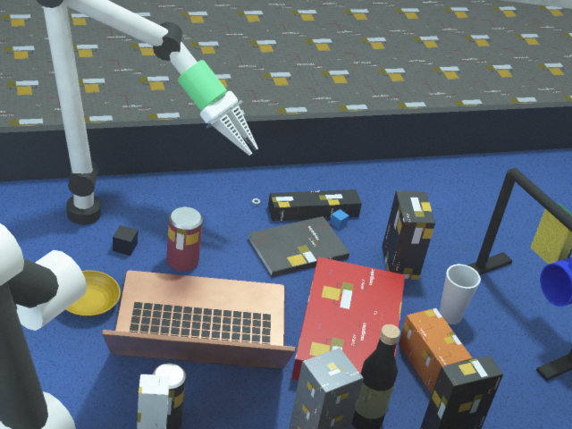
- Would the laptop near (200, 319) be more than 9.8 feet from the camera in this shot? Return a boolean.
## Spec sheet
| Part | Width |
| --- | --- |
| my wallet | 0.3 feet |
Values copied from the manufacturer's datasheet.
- False
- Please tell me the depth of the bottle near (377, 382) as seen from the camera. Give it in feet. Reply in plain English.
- Relative to the camera, the bottle near (377, 382) sits at a depth of 5.4 feet.
